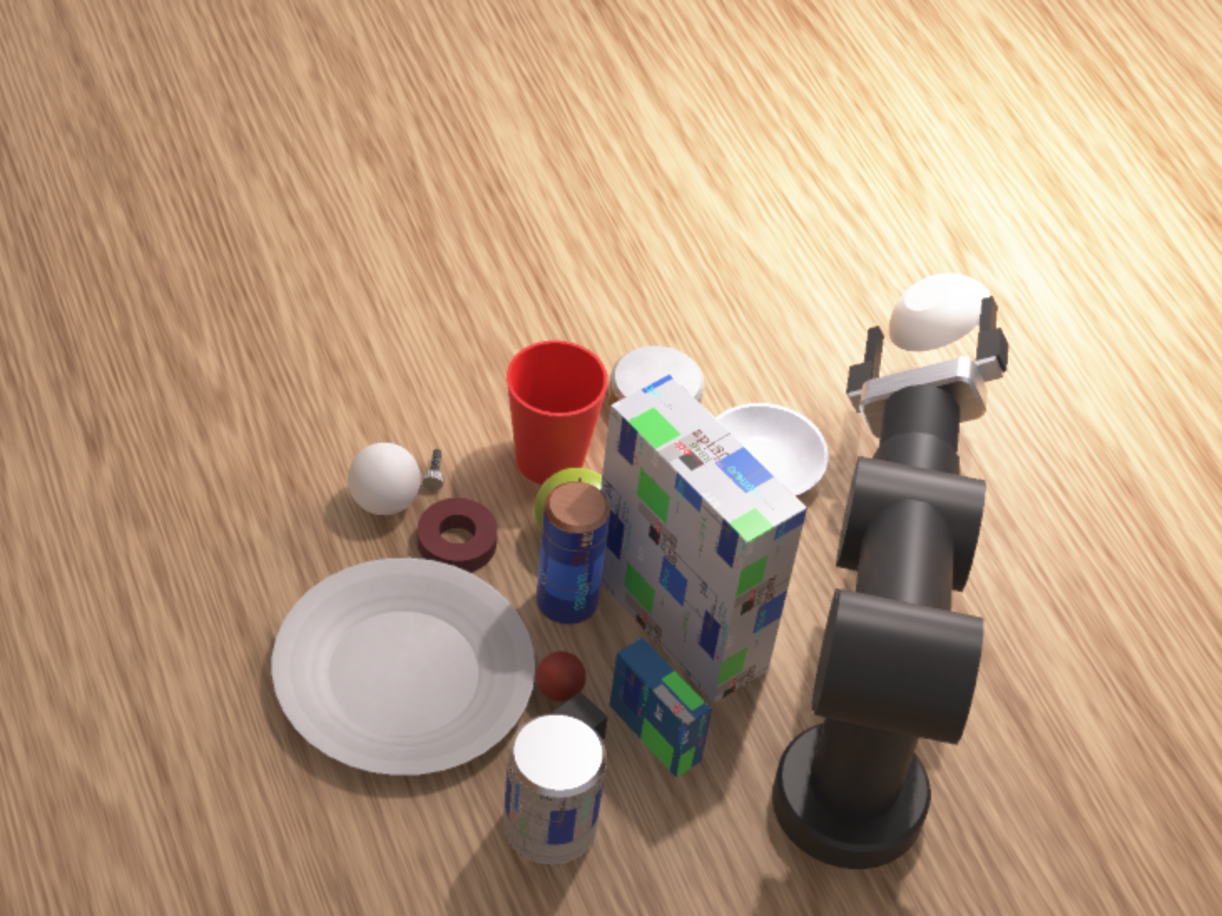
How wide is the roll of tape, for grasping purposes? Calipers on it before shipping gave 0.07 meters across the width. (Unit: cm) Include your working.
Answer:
True size = 7.0 cm (from the question)
No estimate is needed, so the answer is 7.0 cm.
